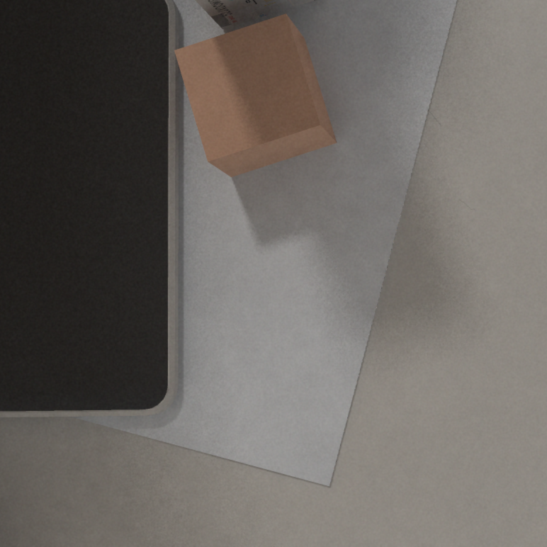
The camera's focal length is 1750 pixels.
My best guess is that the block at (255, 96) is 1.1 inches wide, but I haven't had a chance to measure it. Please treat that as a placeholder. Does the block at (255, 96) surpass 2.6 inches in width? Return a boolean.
False

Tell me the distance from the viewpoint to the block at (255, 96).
Around 22.2 inches

